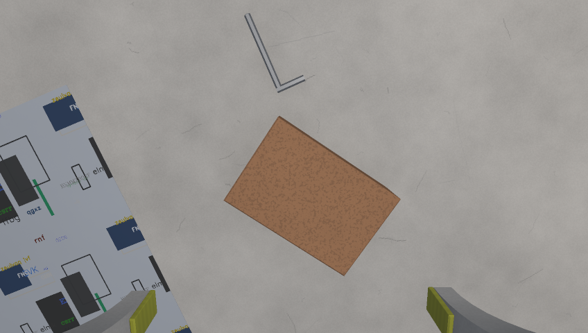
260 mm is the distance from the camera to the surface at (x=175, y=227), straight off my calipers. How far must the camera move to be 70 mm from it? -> That would be 190 mm.
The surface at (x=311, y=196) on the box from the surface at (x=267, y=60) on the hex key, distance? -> 98 mm
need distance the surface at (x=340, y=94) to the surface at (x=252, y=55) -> Straight line: 67 mm.
